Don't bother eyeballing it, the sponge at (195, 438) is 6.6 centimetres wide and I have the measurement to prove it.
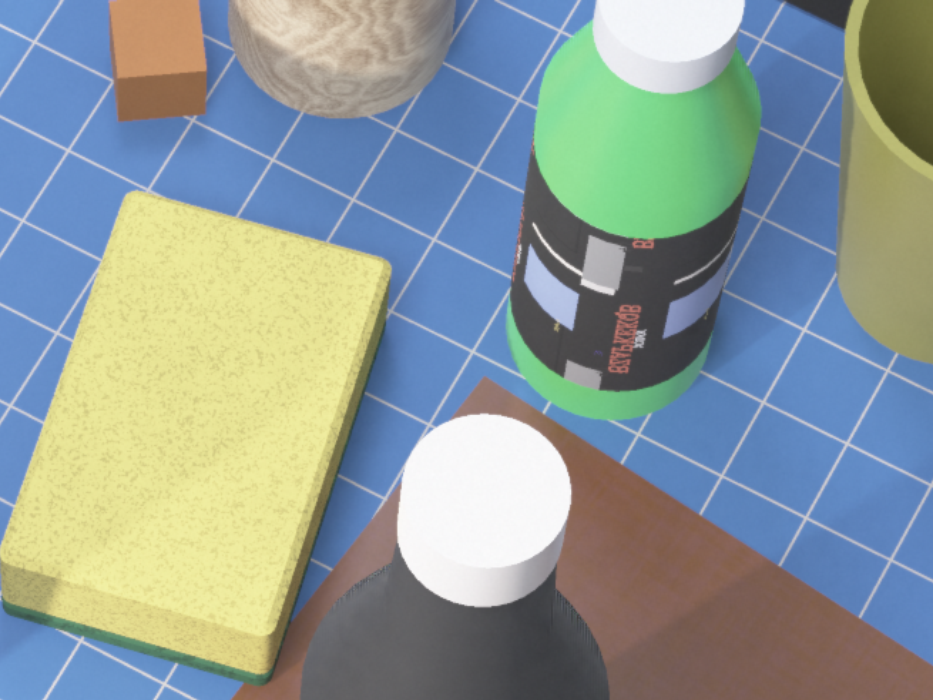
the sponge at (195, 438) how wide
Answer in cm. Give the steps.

Actual size = 6.6 cm (your figure)
Answer: 6.6 cm
